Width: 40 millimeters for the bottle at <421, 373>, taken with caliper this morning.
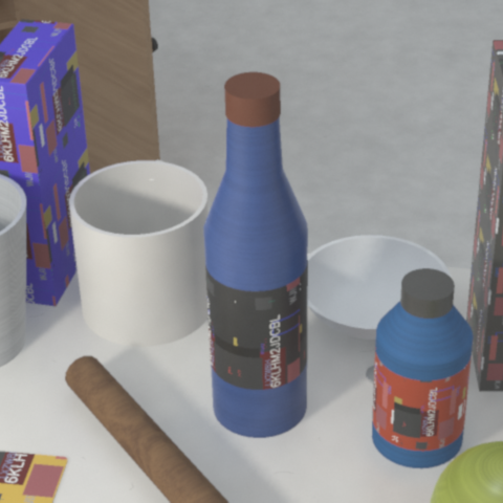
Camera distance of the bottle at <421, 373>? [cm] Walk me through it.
Physical size = 4.0 cm (given)
Opposite edges: (374, 366), (469, 370)
Apparent size = √((469 - 374)² + (370 - 366)²) = 95 px
Focal length ≈ 1330 px
Distance = focal length × physical size / apparent size = 1330 × 4.0 / 95 = 56.0 cm
